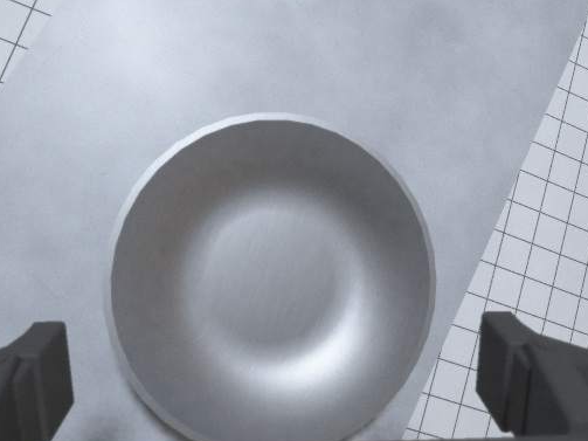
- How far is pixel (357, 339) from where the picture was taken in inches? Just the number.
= 9.3
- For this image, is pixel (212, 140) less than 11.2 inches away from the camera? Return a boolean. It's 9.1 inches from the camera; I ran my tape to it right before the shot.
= True
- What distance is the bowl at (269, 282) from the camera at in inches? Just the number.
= 10
